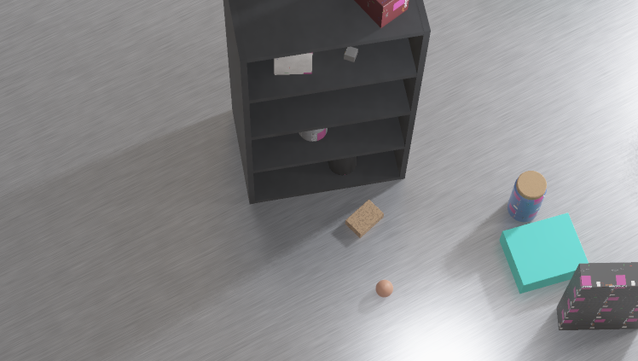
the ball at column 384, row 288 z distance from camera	3.18 meters
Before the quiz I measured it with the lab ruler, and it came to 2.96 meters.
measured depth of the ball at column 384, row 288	2.96 meters
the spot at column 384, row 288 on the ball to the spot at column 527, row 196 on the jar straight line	0.35 meters
